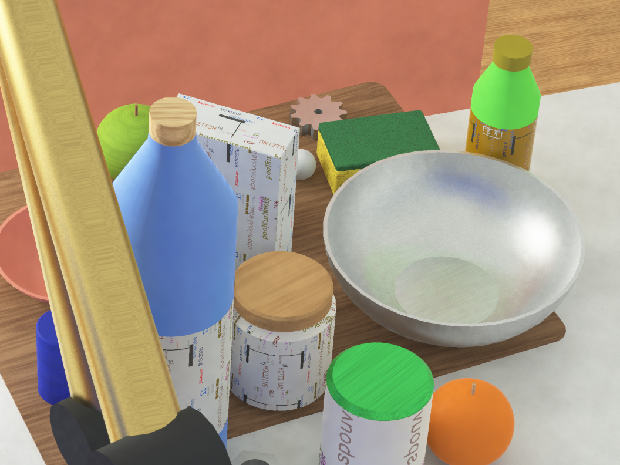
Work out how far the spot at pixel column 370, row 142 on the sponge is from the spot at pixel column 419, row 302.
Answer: Around 16 cm, point to point.
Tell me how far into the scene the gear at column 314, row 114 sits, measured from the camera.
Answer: 198 cm or so.
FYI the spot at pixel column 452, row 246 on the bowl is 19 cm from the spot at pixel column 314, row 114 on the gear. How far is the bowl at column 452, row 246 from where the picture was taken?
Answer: The depth is 191 cm.
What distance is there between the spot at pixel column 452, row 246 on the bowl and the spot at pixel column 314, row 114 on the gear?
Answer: It's 19 cm, as stated.
